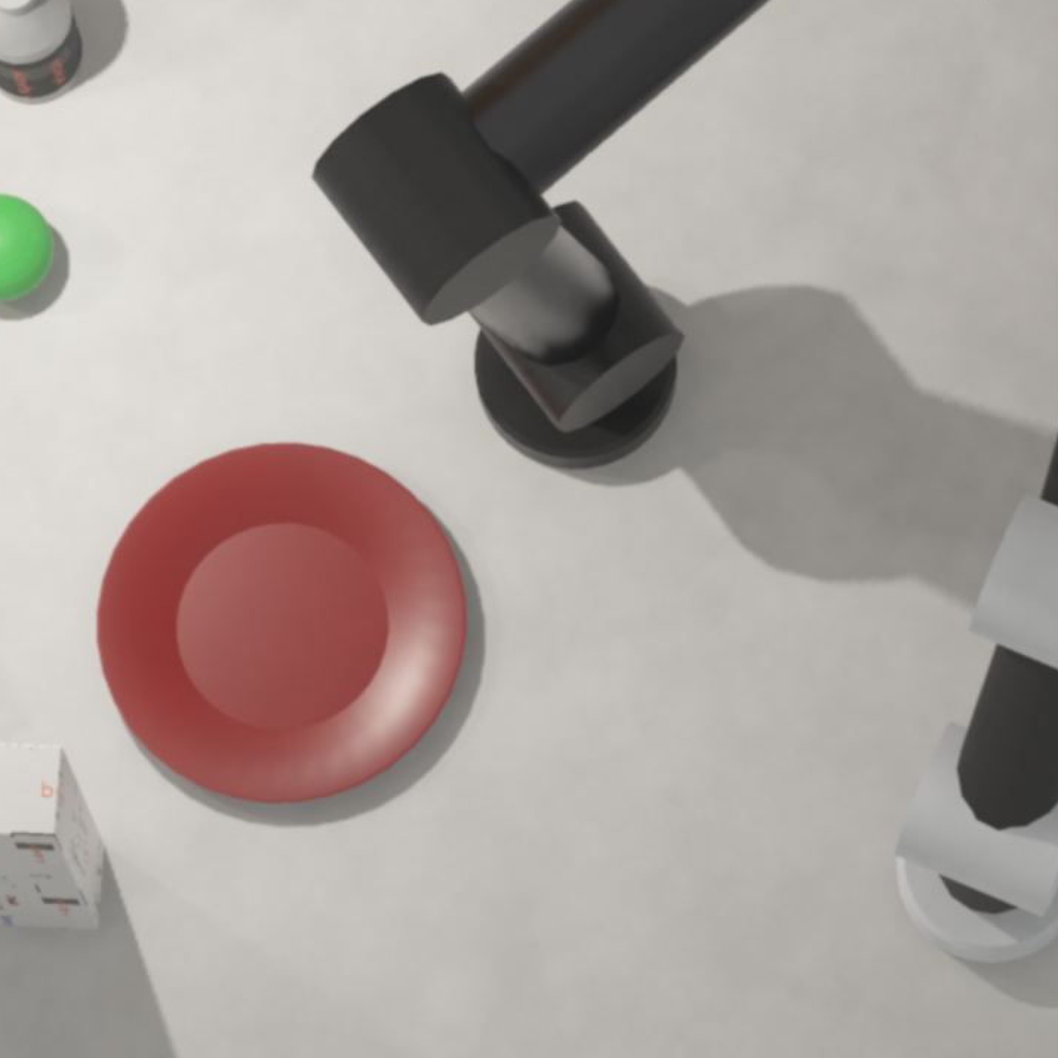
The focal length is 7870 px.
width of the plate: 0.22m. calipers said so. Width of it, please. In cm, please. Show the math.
Real span: about 22.0 cm, as given
There's nothing to calculate: the width is 22.0 cm.
